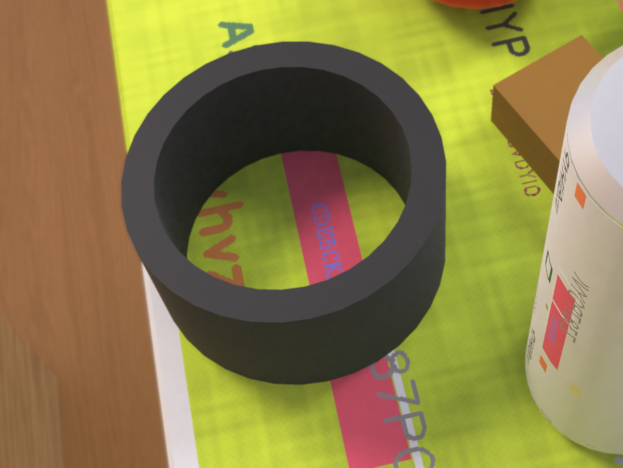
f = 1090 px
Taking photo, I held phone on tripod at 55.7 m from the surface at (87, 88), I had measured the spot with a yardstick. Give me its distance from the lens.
Roughly 55.7 inches. The 55.7 m figure must have the wrong number or unit.
